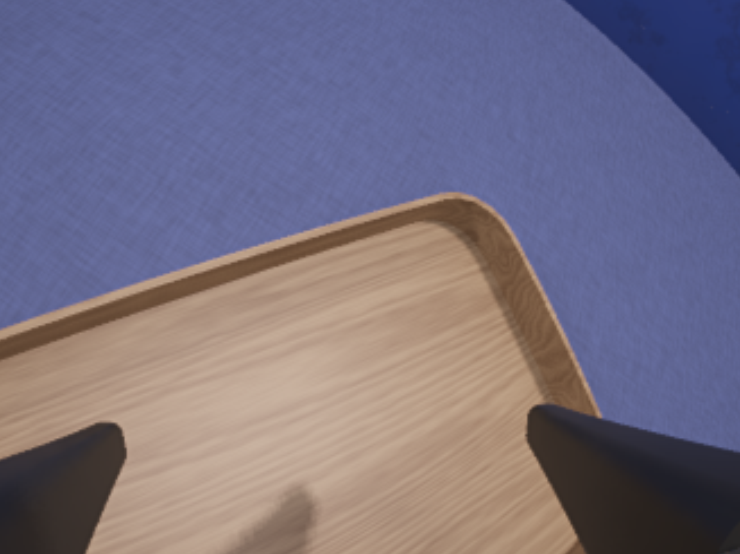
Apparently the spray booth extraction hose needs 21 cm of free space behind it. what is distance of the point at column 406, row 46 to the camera 28 cm.
